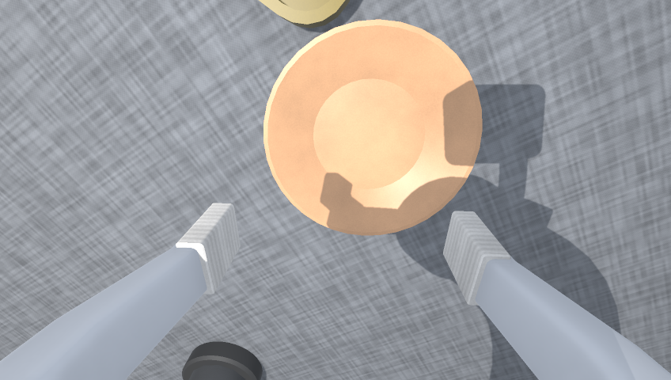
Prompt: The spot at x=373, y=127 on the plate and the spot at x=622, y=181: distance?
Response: ~8 inches

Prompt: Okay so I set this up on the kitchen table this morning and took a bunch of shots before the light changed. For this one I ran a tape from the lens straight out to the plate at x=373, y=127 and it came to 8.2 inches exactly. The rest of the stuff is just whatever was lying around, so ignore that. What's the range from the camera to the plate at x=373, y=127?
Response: 8.2 inches

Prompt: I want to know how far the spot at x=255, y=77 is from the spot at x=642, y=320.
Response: ~16.9 inches

